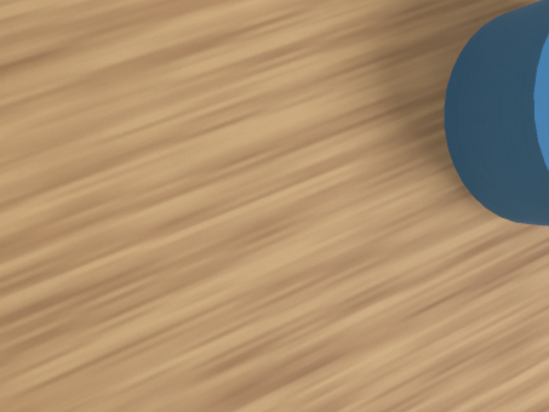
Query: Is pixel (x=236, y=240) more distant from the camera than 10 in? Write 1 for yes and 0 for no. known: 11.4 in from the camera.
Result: 1
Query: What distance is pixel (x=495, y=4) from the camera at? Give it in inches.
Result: 13.3
